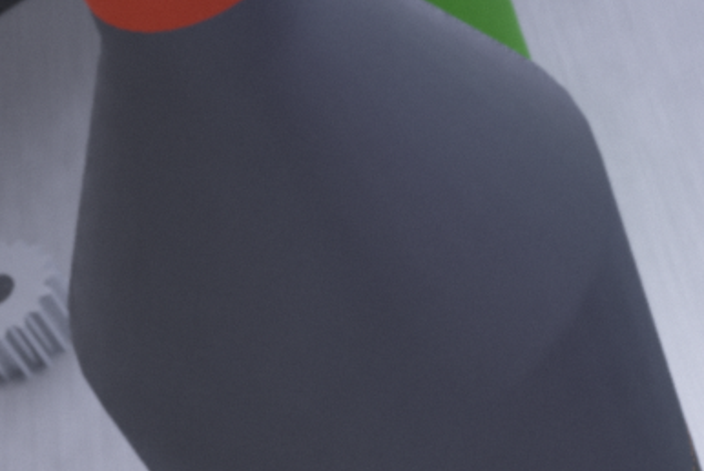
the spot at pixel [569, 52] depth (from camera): 62.6 cm
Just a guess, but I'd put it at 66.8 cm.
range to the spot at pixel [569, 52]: 62.6 cm
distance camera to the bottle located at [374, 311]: 25.9 cm
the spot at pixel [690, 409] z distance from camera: 53.1 cm
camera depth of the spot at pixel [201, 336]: 26.4 cm
